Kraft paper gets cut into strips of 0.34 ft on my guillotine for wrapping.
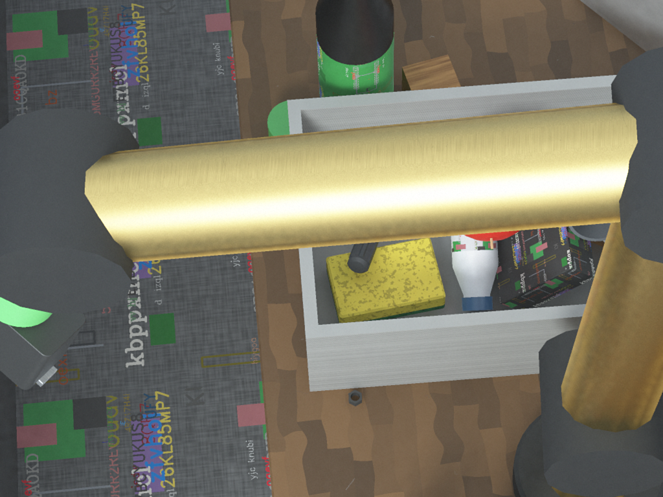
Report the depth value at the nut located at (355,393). ~6.6 ft
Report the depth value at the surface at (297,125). ~6.7 ft
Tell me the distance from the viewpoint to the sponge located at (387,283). ~6.7 ft
